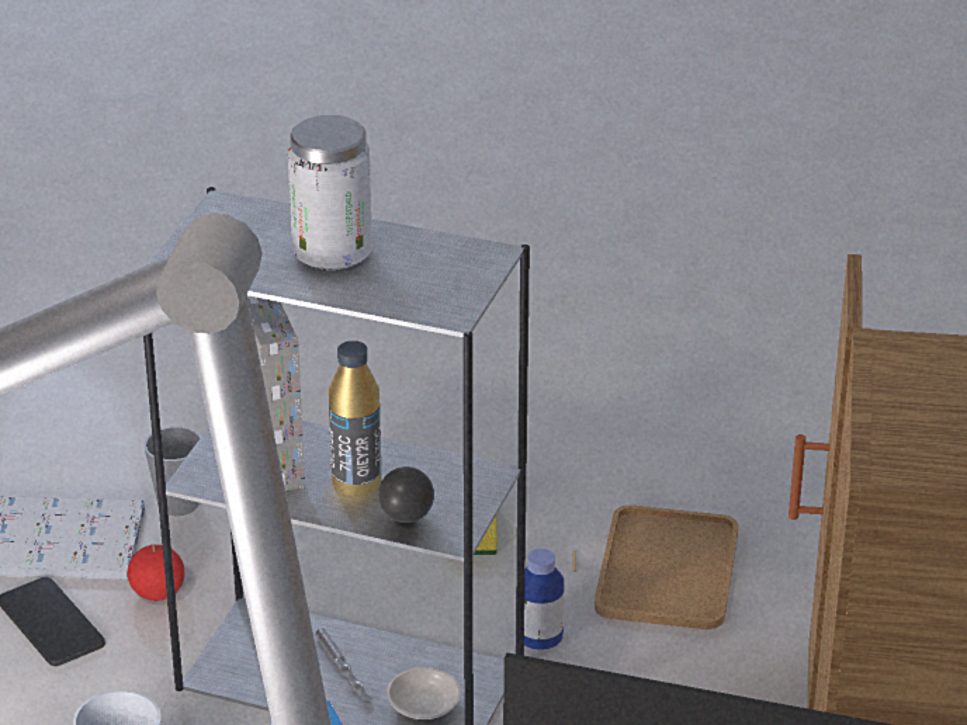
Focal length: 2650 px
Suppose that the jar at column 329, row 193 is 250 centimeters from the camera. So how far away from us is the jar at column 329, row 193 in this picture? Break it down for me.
Distance = 250.0 cm (from the question)
So the depth is 250.0 cm.
